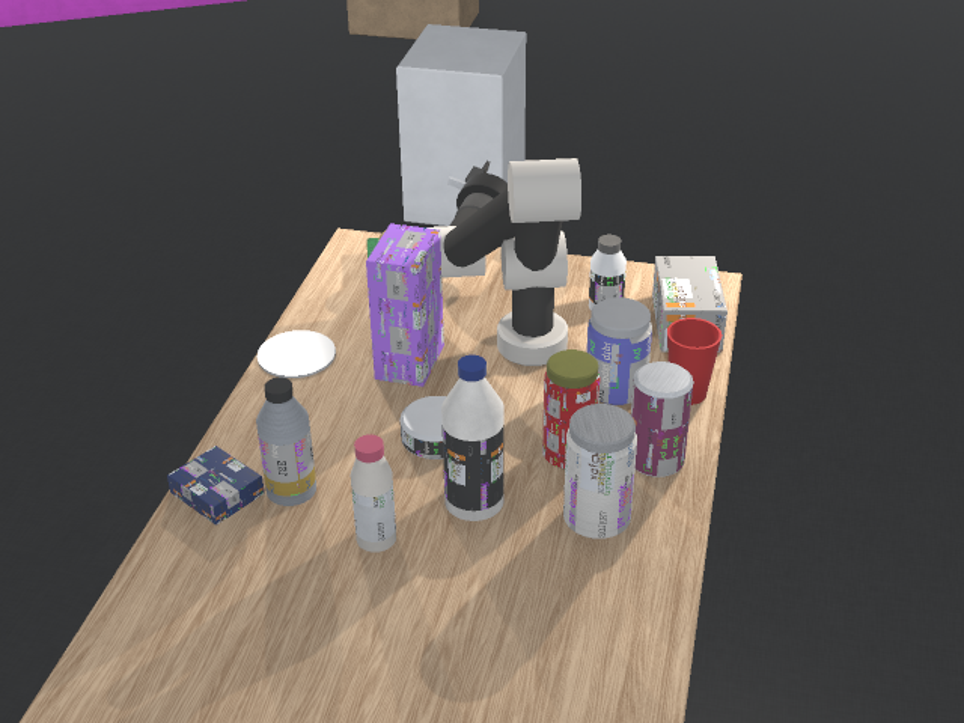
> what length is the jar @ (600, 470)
Roughly 15 centimeters
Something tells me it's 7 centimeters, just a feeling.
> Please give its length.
Roughly 15 centimeters
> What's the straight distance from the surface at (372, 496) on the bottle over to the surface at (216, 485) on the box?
Roughly 21 centimeters
